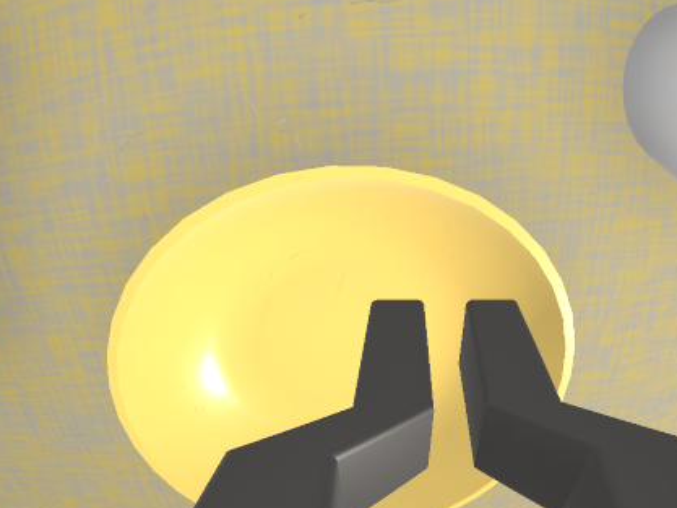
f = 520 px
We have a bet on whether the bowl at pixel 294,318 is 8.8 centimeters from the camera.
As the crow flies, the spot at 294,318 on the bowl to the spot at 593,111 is 11.5 centimeters.
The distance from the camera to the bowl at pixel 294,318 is 16.4 centimeters.
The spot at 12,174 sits 14.1 centimeters from the camera.
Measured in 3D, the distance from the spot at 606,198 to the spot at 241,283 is 12.2 centimeters.
